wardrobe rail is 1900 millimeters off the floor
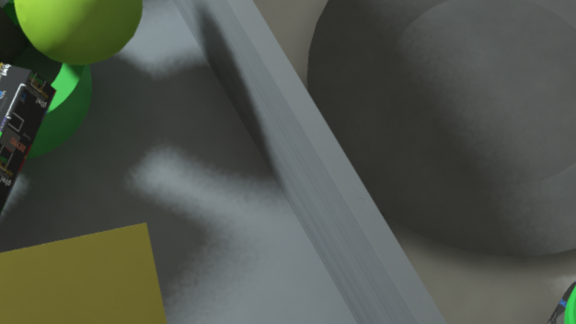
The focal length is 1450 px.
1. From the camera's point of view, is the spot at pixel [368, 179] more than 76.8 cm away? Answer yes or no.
Yes
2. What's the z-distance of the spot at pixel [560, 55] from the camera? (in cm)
97.1 cm
